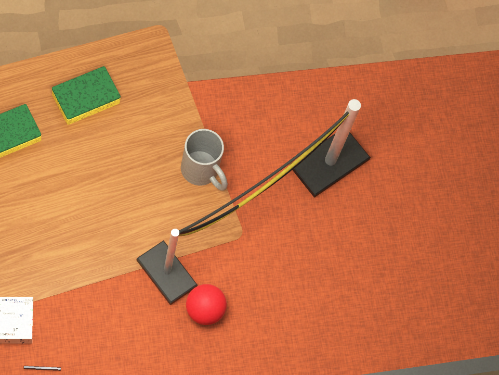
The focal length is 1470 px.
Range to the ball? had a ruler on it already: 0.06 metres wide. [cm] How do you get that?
Real size = 6.0 cm (given)
Opposite edges: (186, 304), (226, 304)
Size in pixels = 226 - 186 = 40 px
Depth = focal length × real size / size in pixels = 1470 × 6.0 / 40 = 220.5 cm
